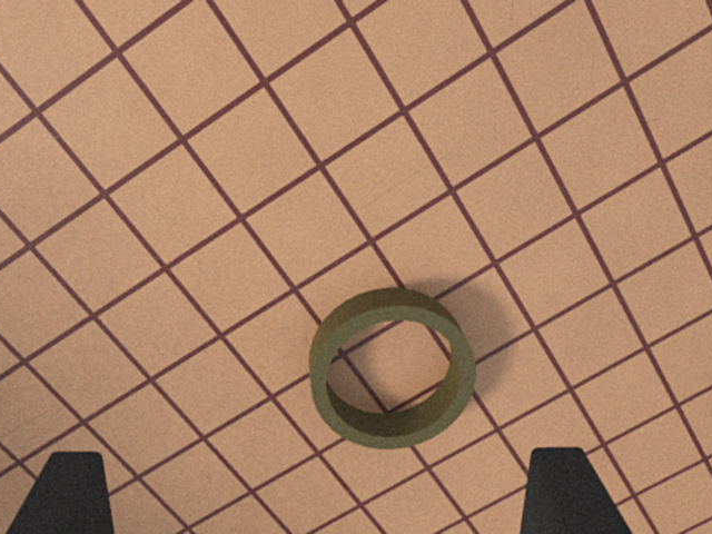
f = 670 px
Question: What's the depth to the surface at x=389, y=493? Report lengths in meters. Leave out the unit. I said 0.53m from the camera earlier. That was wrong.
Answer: 0.435

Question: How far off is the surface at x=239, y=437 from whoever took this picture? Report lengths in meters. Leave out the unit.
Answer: 0.407

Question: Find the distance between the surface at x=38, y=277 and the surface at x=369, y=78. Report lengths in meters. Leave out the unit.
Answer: 0.207

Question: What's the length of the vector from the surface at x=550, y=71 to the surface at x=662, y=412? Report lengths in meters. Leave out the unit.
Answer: 0.231

